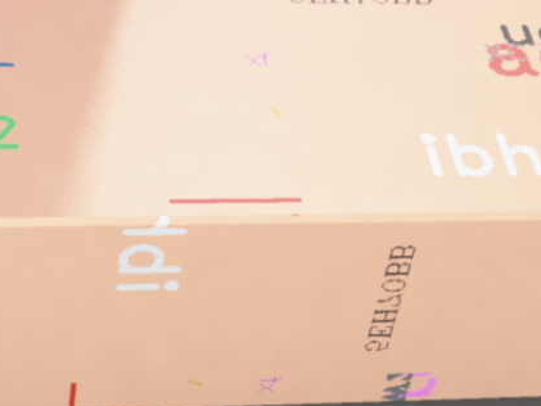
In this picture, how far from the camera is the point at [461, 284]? 24.9 centimetres
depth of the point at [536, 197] 24.4 centimetres
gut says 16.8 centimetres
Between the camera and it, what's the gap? 24.4 centimetres
